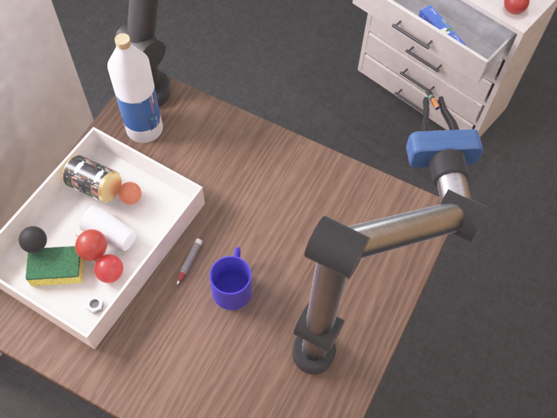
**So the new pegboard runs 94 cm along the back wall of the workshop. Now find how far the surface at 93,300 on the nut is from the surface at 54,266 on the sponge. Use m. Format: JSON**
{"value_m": 0.11}

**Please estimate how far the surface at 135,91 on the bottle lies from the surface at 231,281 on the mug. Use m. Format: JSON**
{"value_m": 0.46}

